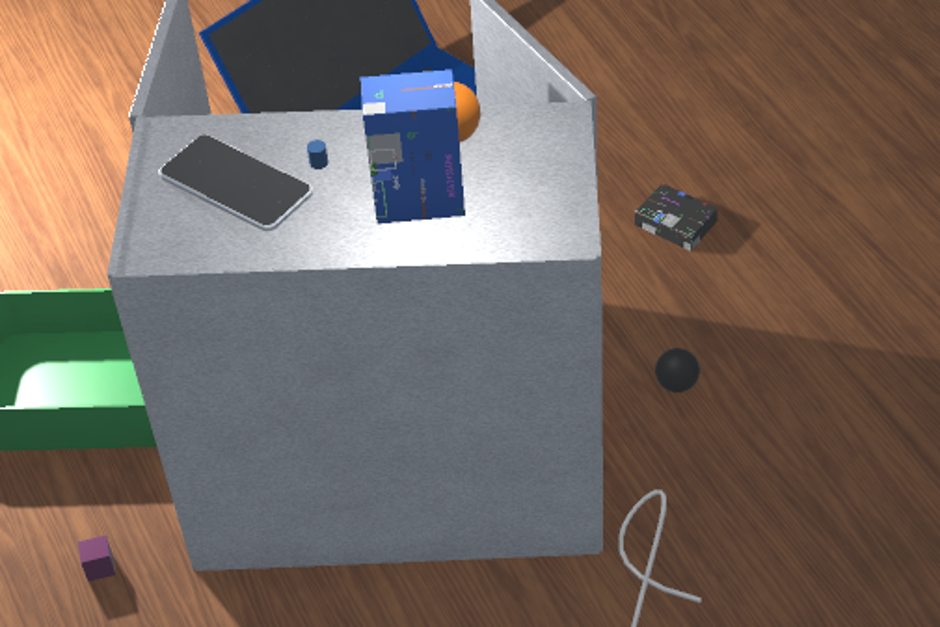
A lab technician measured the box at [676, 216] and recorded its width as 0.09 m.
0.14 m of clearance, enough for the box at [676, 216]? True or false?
True.

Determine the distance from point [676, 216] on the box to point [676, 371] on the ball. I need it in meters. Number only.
0.28

